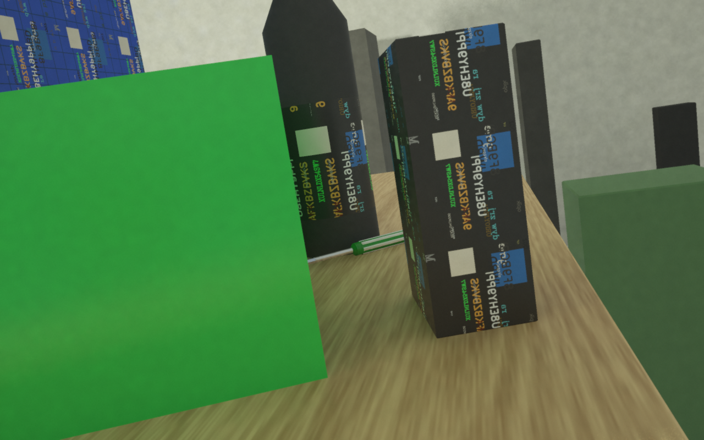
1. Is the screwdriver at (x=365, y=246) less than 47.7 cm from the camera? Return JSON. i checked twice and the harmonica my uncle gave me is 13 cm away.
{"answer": false}
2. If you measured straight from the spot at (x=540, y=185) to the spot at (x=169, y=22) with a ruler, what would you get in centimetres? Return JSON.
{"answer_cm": 264.5}
